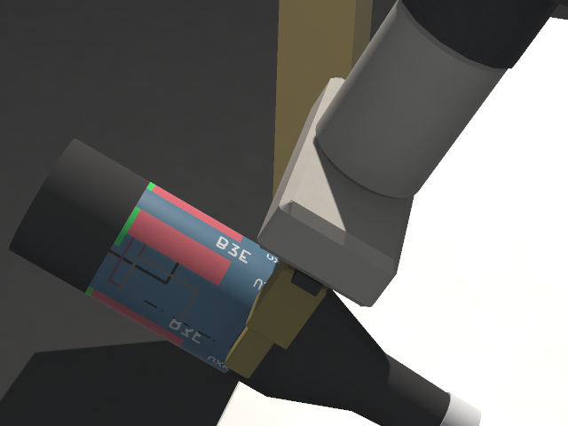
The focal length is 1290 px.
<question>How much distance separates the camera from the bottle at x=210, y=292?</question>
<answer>57.6 cm</answer>
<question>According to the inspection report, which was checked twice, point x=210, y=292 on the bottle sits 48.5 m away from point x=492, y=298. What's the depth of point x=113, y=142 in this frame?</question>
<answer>256.9 cm</answer>
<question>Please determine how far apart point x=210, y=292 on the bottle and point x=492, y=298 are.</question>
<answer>That 48.5 m doesn't fit this picture. I'd estimate 48.5 cm.</answer>
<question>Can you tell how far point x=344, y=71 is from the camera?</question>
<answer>170 cm</answer>
